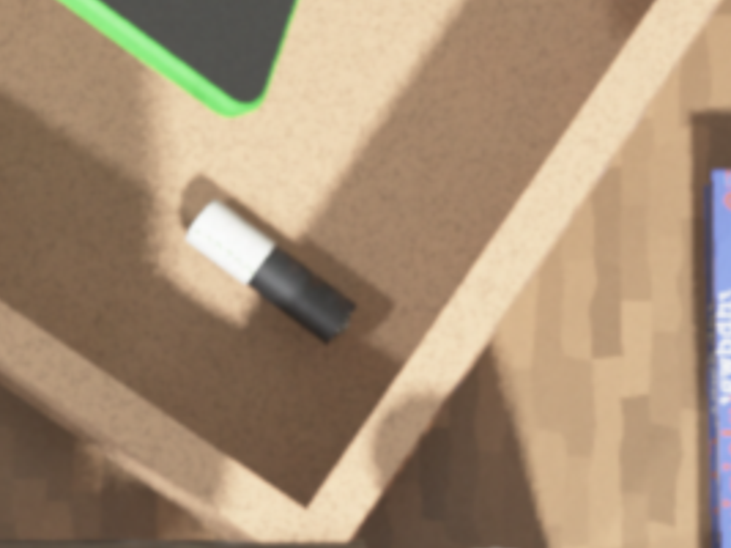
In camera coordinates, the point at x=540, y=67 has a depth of 121.2 cm.
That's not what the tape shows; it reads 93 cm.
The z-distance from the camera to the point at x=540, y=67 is 93 cm.
